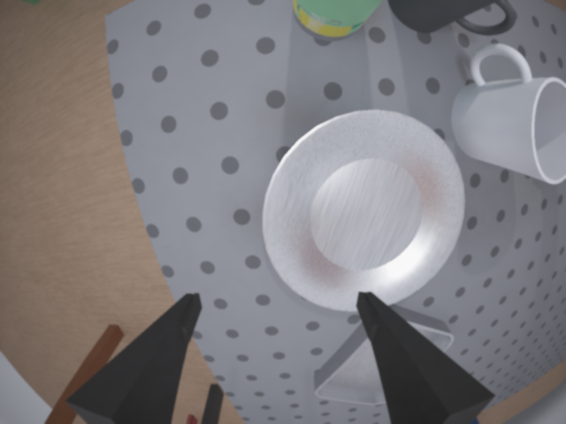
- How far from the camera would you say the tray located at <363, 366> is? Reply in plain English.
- Along the camera's viewing axis, the tray located at <363, 366> is 34.1 cm out.
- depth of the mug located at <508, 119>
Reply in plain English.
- Along the camera's viewing axis, the mug located at <508, 119> is 14.1 cm out.
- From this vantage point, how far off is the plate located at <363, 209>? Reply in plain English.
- The plate located at <363, 209> has a depth from the camera of 25.5 cm.
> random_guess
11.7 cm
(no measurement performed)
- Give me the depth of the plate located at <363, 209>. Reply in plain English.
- The camera depth at the plate located at <363, 209> is 25.5 cm.
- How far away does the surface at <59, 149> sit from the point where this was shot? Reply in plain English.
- Seen from the camera, the surface at <59, 149> lies at a depth of 88.9 cm.
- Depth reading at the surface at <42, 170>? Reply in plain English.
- Seen from the camera, the surface at <42, 170> lies at a depth of 91.9 cm.
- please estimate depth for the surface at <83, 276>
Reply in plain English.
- The camera depth at the surface at <83, 276> is 111.9 cm.
